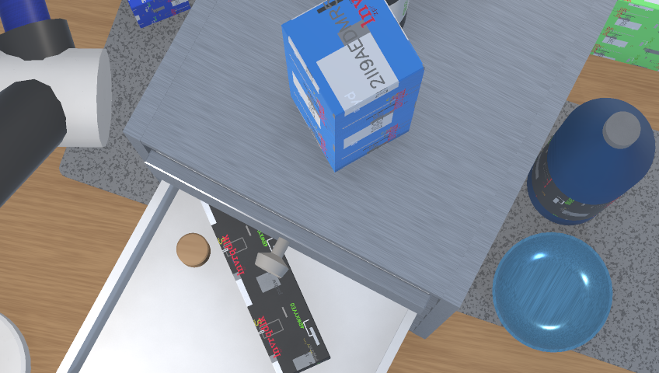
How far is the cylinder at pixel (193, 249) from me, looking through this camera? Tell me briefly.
It's 1308 millimetres away.
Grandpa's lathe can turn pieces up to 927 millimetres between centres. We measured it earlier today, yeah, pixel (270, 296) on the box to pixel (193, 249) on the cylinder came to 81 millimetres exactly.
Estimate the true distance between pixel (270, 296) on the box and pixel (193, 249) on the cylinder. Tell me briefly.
You said it's 81 millimetres.
